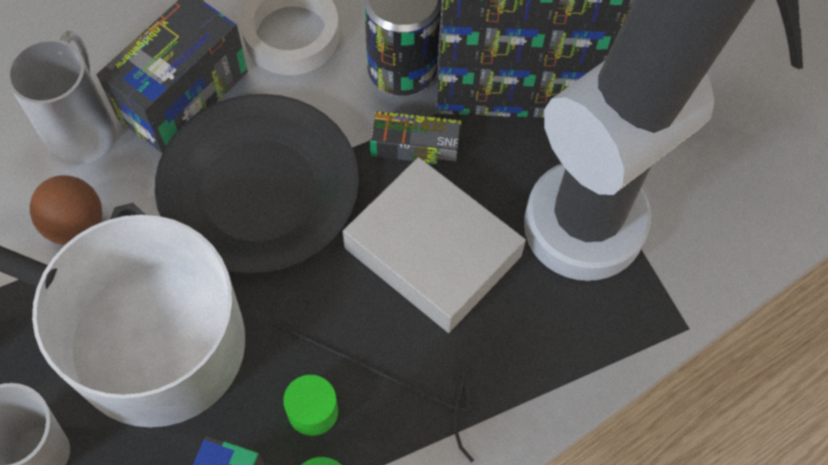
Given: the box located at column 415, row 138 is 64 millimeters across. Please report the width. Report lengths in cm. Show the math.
Actual size = 6.4 cm (your figure)
So the width is 6.4 cm.
